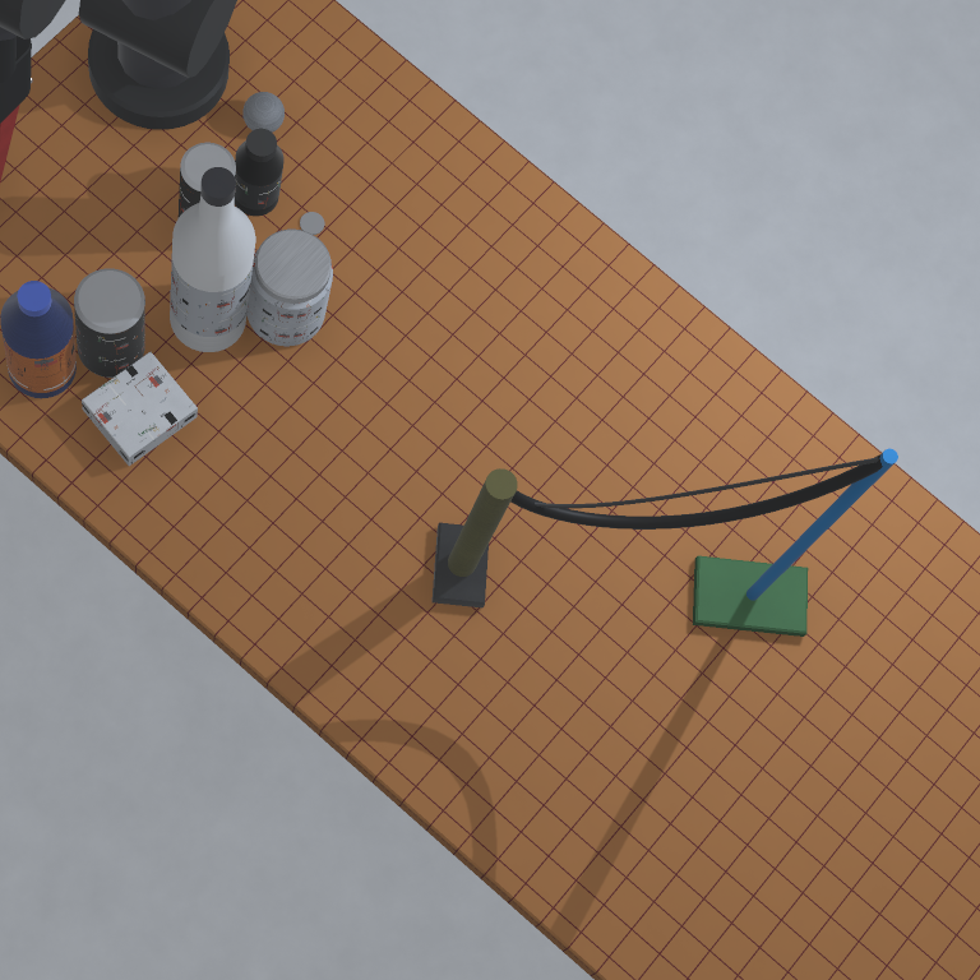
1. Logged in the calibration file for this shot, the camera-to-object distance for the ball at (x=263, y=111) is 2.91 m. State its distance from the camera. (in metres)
2.91 m
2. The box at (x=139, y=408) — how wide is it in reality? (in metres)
approx. 0.11 m
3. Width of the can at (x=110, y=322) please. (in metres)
approx. 0.08 m
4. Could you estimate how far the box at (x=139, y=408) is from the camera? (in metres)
approx. 2.78 m
